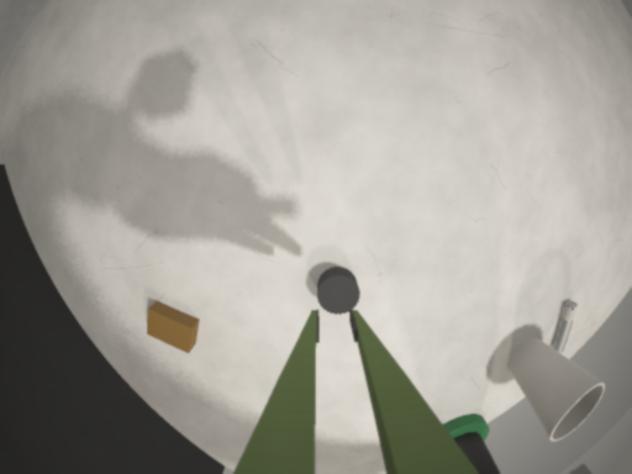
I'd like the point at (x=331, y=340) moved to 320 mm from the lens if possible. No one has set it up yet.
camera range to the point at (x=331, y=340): 233 mm
